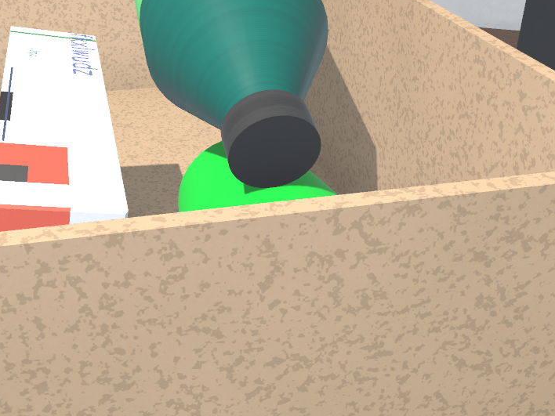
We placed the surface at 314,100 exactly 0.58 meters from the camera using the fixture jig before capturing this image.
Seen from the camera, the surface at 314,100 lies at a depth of 0.58 meters.
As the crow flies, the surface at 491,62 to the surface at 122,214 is 0.174 meters.
